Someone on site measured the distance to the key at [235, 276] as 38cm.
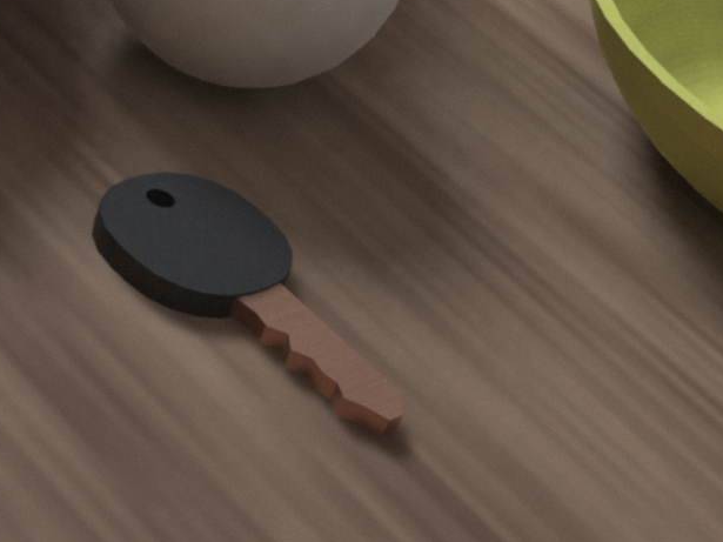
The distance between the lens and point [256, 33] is 40.9cm.
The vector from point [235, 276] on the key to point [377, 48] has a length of 11.1cm.
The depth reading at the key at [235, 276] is 38cm.
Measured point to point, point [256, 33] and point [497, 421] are 8.6cm apart.
